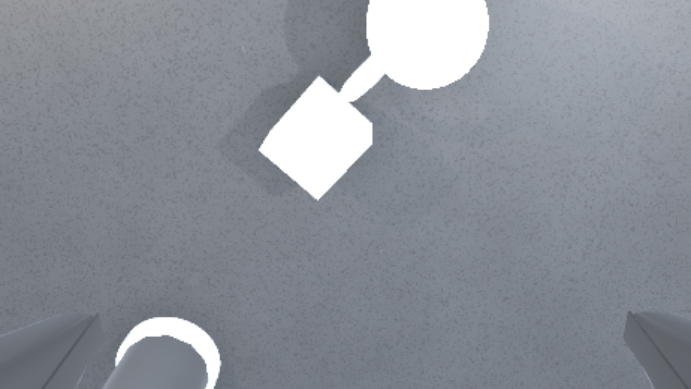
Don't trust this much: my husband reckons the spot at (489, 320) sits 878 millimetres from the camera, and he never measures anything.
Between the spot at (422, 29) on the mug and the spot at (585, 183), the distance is 180 millimetres.
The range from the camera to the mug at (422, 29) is 459 millimetres.
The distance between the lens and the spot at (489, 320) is 544 millimetres.
